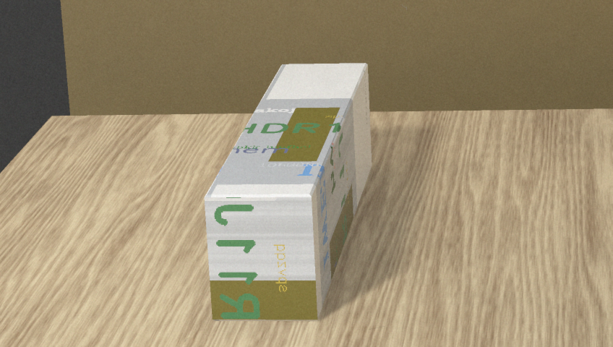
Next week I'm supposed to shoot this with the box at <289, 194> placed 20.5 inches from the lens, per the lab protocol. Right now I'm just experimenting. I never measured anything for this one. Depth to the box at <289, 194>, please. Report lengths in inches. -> 27.9 inches, roughly.
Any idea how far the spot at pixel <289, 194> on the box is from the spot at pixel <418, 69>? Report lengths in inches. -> Around 14.1 inches, point to point.
